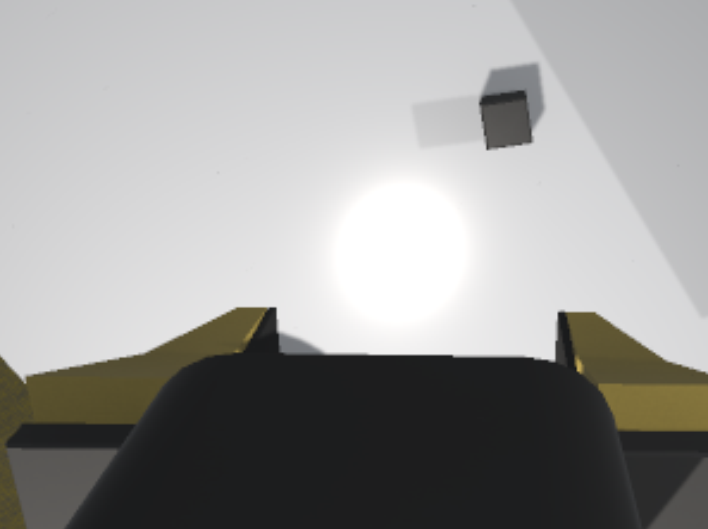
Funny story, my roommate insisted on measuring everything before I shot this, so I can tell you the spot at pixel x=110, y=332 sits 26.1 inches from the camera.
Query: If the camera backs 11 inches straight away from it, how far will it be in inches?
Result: 37.1 inches.
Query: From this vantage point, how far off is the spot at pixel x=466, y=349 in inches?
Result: 24.2 inches.
